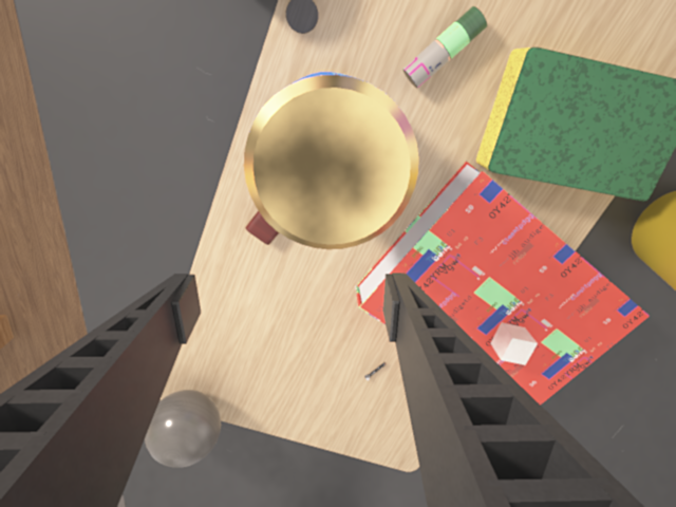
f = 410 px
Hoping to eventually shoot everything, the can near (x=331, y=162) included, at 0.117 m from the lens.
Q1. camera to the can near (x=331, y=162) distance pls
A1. 0.149 m

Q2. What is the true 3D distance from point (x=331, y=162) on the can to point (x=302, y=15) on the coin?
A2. 0.134 m

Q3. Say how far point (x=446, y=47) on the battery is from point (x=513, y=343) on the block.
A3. 0.193 m

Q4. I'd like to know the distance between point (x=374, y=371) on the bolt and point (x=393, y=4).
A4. 0.263 m

